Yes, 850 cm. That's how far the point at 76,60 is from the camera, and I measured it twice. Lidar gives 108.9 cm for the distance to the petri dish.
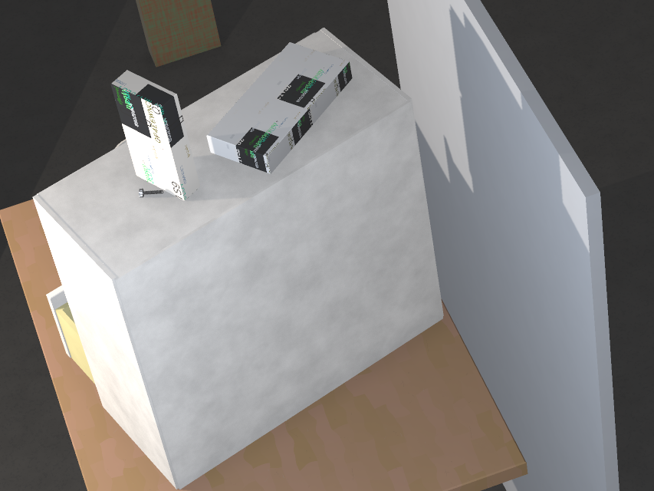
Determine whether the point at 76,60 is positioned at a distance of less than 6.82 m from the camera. No.
